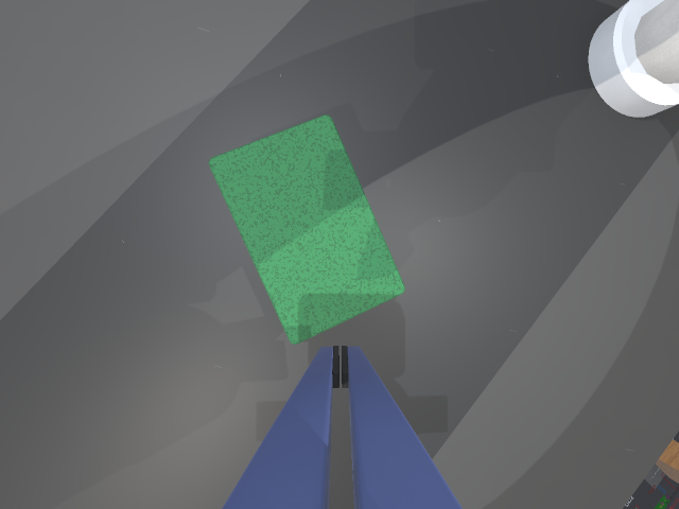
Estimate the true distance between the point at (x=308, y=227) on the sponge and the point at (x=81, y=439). 20.2 cm
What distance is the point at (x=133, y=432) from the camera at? 16.5 cm
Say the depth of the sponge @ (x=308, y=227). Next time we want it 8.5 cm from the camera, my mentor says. 14.3 cm
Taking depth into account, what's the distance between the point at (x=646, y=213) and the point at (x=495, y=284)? 15.1 cm
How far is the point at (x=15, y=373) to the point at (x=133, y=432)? 8 cm
